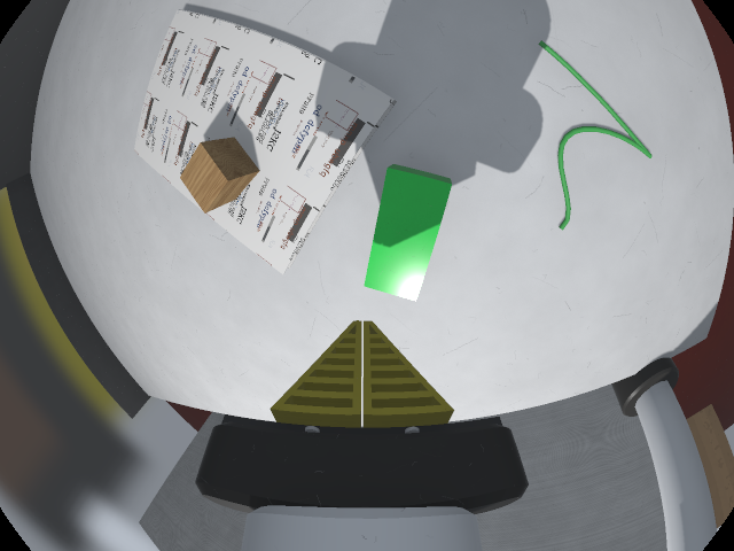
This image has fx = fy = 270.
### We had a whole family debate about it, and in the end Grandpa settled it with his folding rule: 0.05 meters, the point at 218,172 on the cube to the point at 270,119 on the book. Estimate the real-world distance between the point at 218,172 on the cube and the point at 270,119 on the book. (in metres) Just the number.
0.05

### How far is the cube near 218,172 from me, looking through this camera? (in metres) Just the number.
0.142

